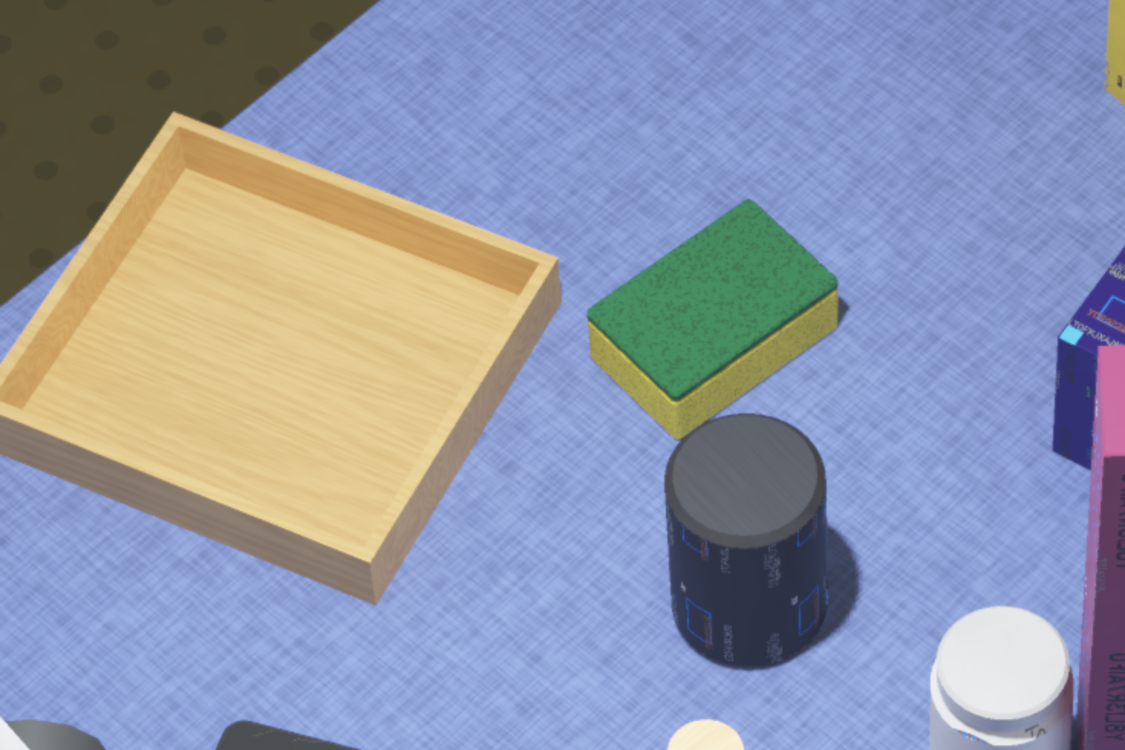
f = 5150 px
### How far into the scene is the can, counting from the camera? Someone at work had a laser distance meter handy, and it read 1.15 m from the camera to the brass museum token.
Approximately 2.33 m

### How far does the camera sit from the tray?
Approximately 2.52 m

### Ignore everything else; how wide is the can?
Approximately 0.07 m

